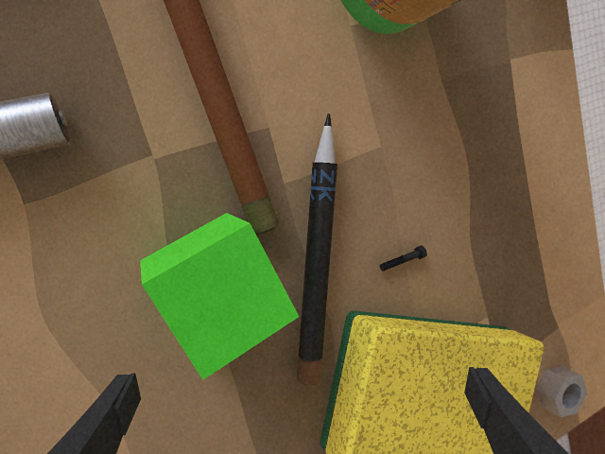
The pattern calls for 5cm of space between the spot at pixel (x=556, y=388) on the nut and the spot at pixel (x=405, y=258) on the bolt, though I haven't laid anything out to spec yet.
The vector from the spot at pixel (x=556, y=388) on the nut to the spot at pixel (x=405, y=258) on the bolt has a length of 14cm.
